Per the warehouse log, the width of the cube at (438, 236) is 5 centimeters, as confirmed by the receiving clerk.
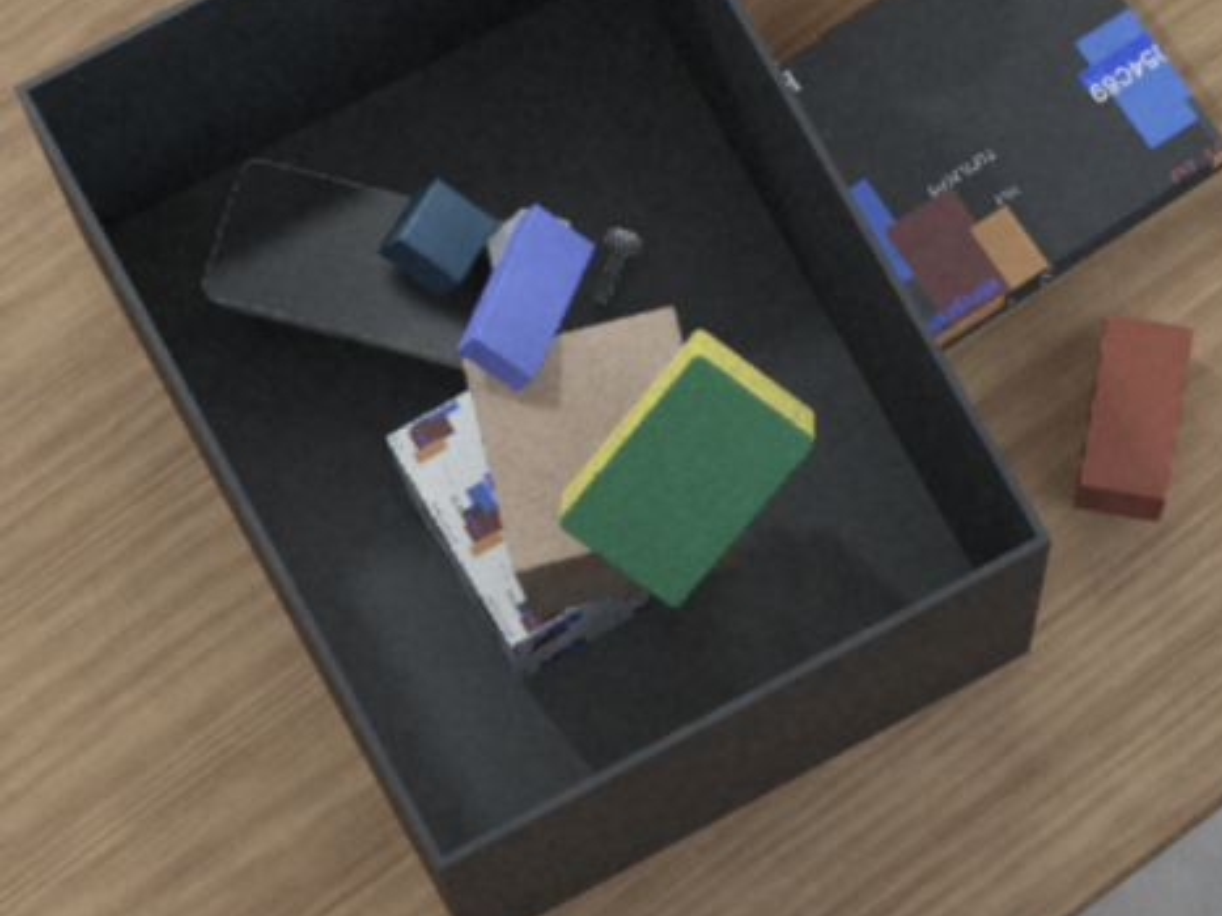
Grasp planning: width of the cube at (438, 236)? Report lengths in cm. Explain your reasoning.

True size = 5.0 cm (your figure)
There's nothing to calculate: the width is 5.0 cm.
